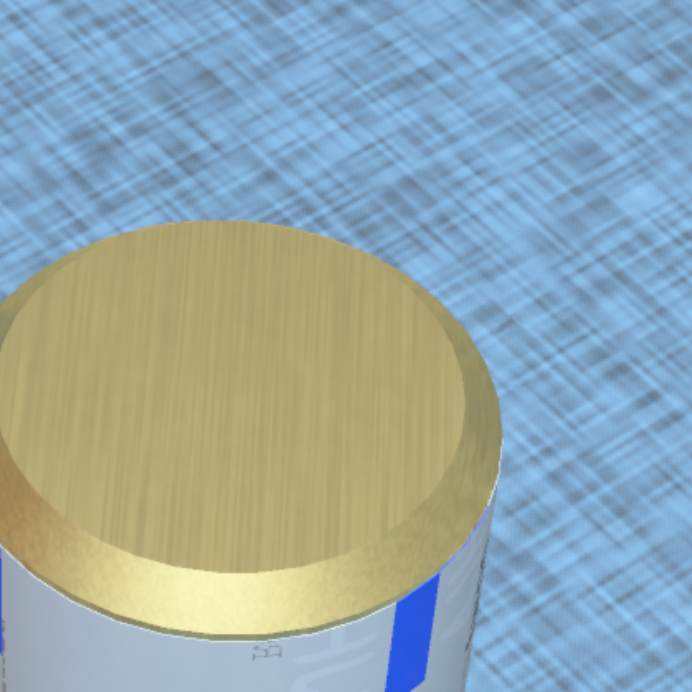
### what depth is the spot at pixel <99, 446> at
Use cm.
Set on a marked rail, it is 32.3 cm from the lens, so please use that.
32.3 cm

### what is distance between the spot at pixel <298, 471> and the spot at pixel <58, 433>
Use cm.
2.3 cm

